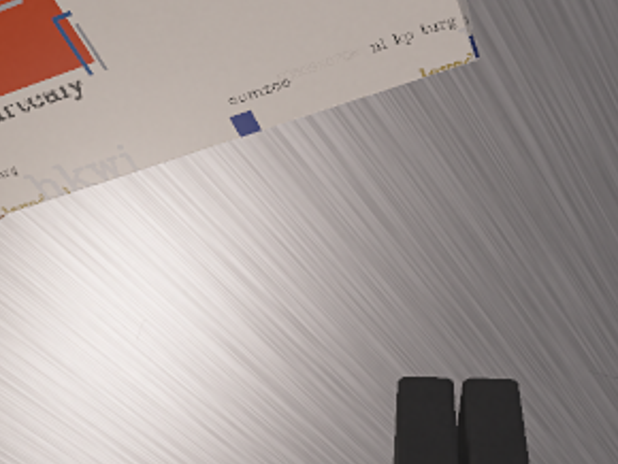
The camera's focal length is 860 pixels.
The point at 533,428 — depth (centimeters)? 32.2 cm
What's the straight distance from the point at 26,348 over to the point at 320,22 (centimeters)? 17.4 cm
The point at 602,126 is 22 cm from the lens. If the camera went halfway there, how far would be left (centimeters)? 11 cm
